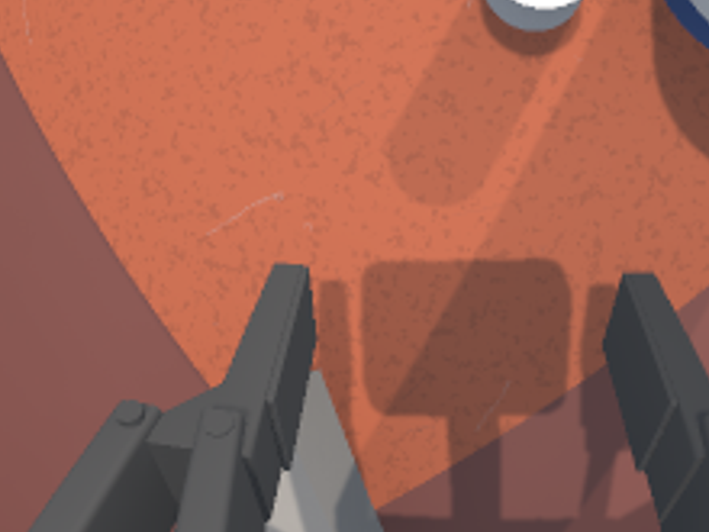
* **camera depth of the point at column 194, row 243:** 17.3 cm
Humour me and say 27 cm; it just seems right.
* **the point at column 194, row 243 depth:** 17.3 cm
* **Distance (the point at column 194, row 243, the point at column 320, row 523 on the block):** 8.6 cm
